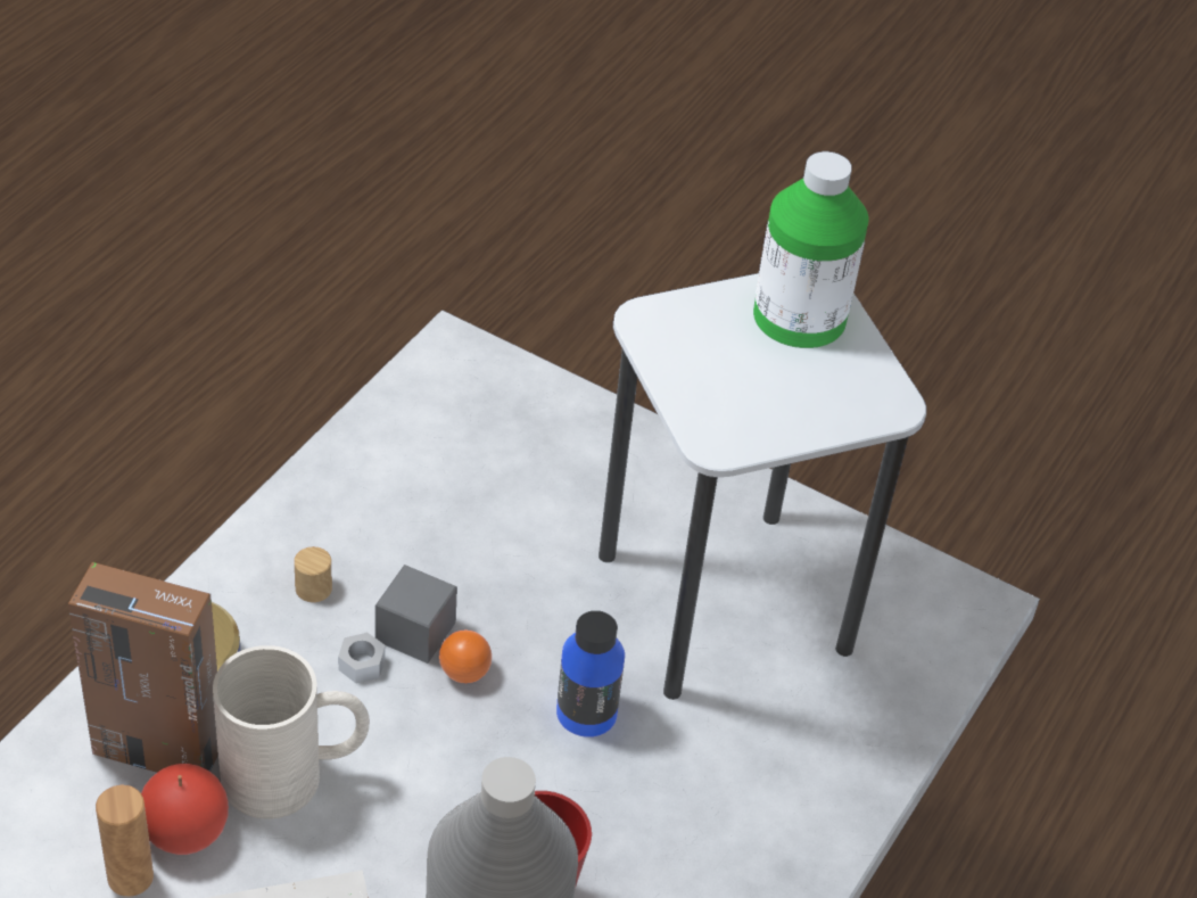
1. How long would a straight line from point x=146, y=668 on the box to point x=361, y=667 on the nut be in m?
0.2 m
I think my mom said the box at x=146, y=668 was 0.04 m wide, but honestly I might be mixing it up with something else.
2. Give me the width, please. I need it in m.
0.1 m
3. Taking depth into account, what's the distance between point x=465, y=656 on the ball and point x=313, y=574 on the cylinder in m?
0.14 m
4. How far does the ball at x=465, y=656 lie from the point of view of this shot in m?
1.59 m
